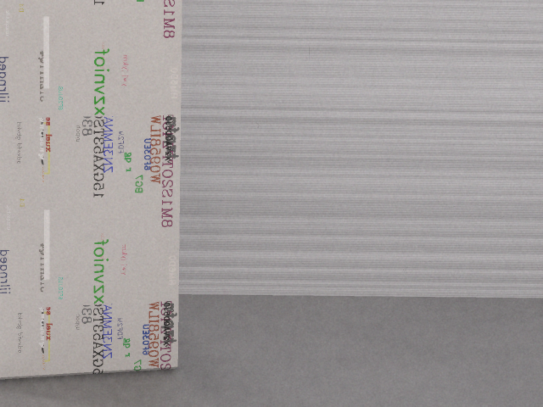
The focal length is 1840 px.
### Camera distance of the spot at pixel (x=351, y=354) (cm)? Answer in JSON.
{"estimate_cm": 54.2}

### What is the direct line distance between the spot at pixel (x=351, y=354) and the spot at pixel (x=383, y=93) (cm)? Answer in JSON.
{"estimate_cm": 10.2}

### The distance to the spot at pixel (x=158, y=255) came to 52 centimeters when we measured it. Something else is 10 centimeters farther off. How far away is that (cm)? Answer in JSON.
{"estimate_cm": 62}

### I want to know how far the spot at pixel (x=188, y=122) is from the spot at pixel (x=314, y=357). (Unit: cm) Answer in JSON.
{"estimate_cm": 10.5}

